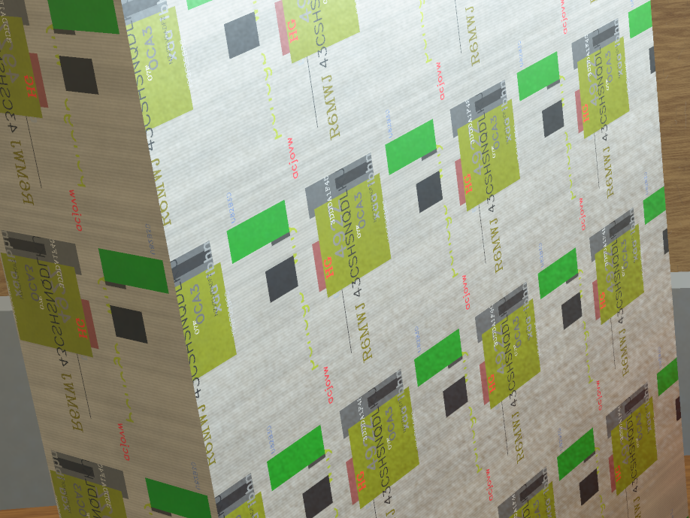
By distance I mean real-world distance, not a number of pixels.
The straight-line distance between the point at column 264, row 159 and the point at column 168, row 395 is 5.3 cm.
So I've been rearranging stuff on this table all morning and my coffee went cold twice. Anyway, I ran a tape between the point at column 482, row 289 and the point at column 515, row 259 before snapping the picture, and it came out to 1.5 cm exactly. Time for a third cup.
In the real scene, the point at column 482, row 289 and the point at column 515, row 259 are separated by 1.5 cm, point to point.
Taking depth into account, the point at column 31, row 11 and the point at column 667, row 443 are 25.4 cm apart.
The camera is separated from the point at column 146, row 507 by 39 cm.
